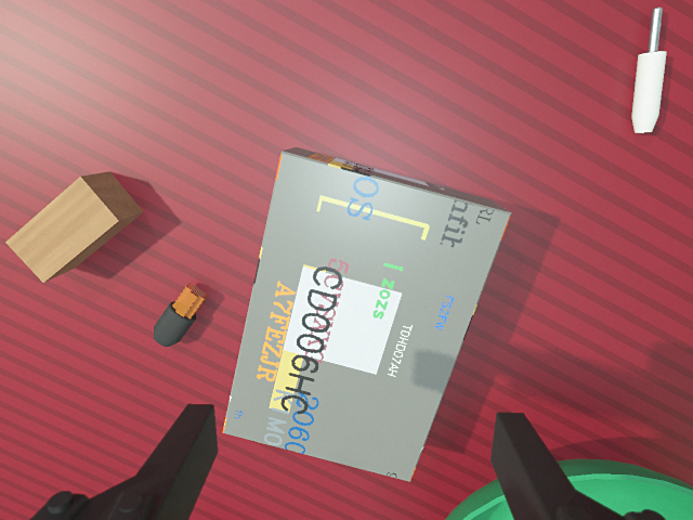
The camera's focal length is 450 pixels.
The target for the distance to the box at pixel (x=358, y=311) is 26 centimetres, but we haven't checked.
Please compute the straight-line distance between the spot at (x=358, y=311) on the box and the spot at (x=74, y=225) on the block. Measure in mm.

144 millimeters

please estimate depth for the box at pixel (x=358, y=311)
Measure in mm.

Its depth is about 205 millimeters.

